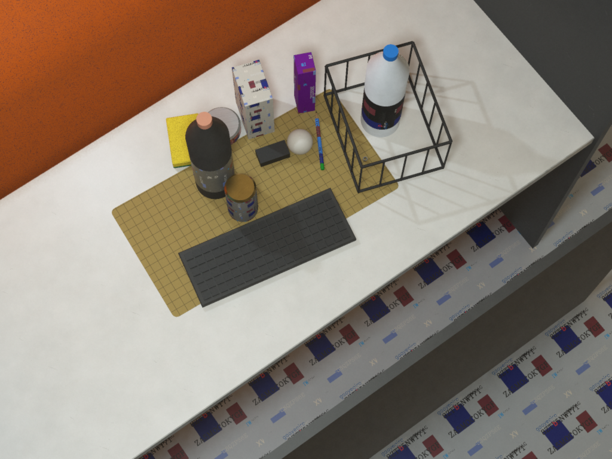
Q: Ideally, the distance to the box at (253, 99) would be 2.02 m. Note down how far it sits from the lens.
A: 2.31 m
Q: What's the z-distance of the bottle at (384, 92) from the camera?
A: 2.26 m
